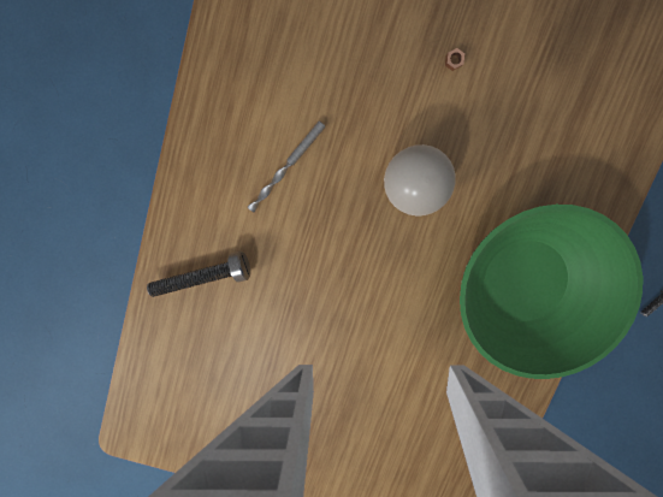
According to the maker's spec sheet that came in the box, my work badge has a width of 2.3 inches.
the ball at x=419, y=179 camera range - 7.2 inches
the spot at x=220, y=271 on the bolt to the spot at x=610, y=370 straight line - 10.8 inches
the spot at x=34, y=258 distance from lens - 9.5 inches
